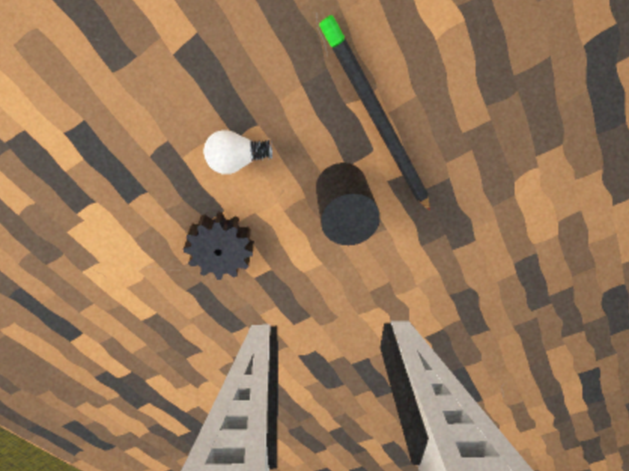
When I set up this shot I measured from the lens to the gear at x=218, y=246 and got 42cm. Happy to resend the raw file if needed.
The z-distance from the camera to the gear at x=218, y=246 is 42cm.
